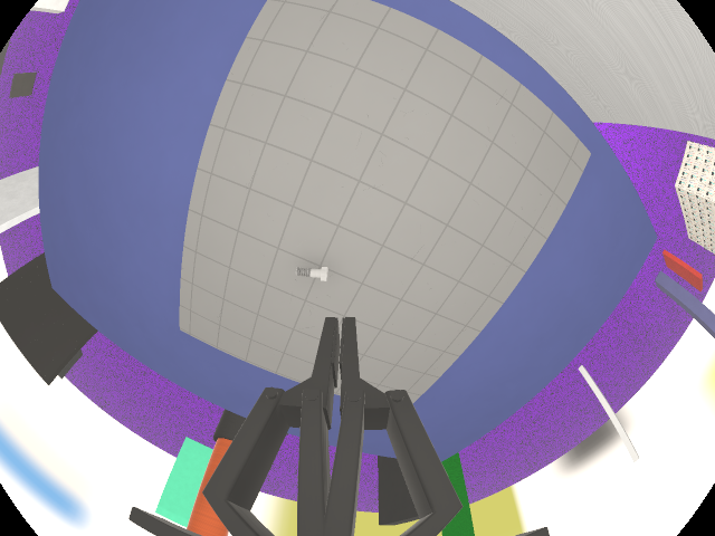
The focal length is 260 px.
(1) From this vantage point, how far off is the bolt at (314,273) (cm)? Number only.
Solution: 22.6
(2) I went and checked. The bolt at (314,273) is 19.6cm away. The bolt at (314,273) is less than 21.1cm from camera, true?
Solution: yes
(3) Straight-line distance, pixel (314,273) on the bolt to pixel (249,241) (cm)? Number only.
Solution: 5.9
